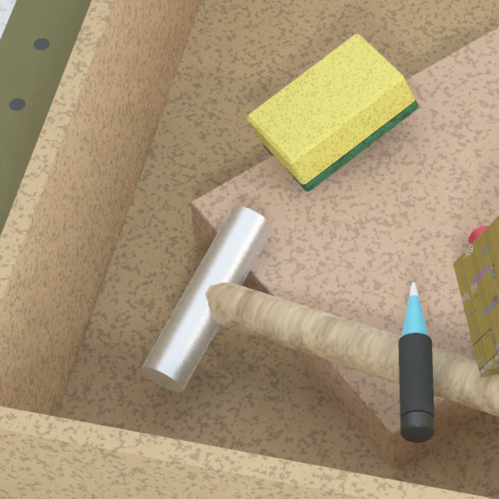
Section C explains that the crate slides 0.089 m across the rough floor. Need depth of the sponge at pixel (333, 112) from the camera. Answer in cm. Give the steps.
Actual span ~ 6.0 cm
Edges: (304, 73), (363, 150)
Apparent span = sqrt((363 - 304)**2 + (150 - 73)**2) = 97 px
Focal length ~ 2400 px
Distance = focal length * actual span / apparent span = 2400 * 6.0 / 97 = 148.5 cm
